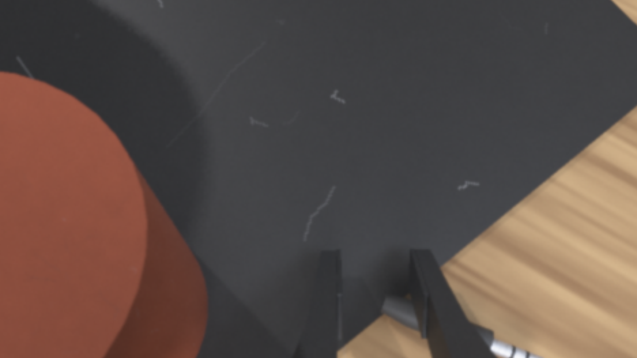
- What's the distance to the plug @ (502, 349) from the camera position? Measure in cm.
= 13.7
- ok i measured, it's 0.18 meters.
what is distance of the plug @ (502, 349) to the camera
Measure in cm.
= 18
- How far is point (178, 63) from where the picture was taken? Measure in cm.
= 21.5
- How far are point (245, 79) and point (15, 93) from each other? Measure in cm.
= 11.1
